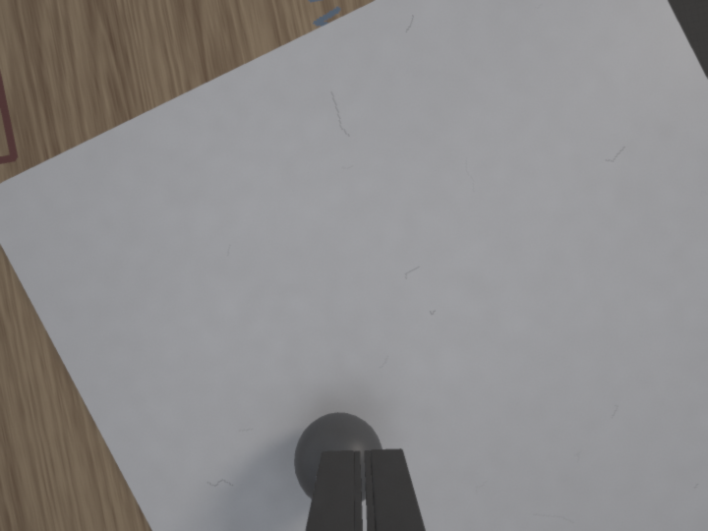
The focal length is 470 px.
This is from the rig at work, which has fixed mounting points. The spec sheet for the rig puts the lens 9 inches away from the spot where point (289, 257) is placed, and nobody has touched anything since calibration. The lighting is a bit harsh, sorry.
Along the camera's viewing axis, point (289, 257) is 9 inches out.
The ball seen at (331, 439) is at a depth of 8 inches.
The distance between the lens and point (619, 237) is 9 inches.
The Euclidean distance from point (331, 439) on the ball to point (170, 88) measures 7 inches.
